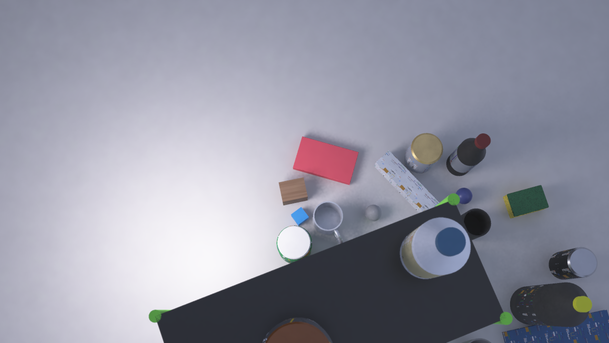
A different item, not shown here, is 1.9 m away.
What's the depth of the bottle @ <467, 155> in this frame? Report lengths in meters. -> I'd estimate 1.45 m.
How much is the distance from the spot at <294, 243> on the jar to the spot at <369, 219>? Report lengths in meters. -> They're about 0.21 m apart.
